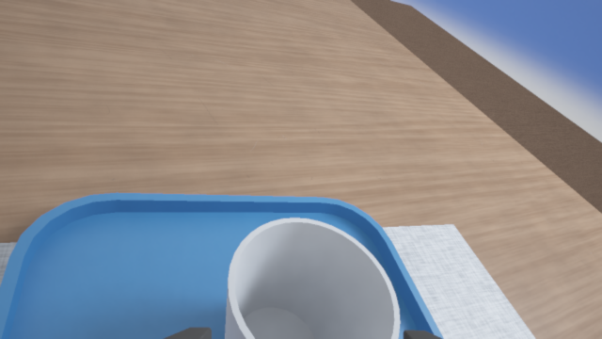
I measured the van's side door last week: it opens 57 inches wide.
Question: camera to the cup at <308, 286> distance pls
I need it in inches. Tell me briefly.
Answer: The range from the camera to the cup at <308, 286> is 9.1 inches.

